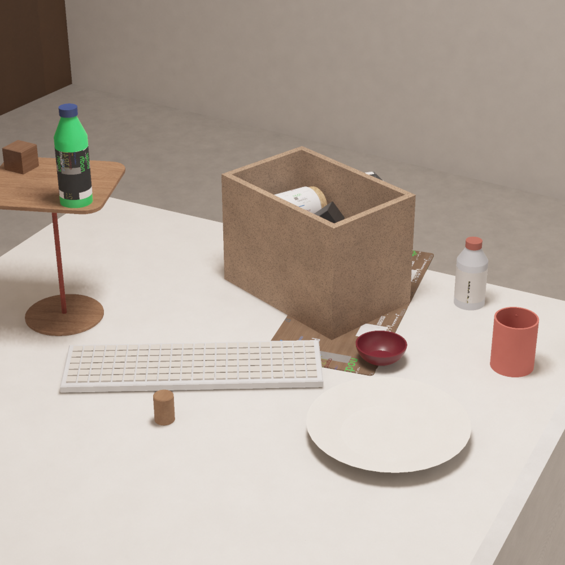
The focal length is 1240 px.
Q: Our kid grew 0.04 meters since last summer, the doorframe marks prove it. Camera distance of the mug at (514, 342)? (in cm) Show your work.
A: Actual size ≈ 12.1 cm
Edge pixels: (511, 377), (517, 306)
Apparent size = √((517 - 511)² + (377 - 306)²) = 71 px
Depth = focal length · actual size / apparent size = 1240 · 12.1 / 71 = 211.3 cm
